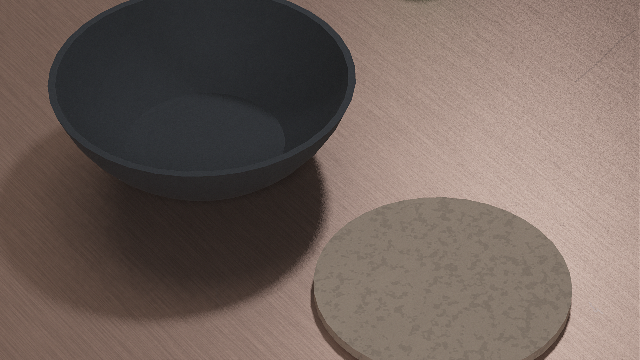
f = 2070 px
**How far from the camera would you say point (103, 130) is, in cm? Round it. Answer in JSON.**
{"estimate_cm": 84}

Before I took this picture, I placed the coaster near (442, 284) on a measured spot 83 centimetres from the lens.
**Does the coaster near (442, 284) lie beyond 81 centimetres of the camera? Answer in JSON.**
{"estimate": true}

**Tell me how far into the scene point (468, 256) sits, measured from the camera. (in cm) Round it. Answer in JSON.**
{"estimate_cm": 84}

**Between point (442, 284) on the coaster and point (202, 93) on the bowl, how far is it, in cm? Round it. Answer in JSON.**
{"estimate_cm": 16}

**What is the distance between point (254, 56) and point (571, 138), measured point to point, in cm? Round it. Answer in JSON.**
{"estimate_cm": 15}

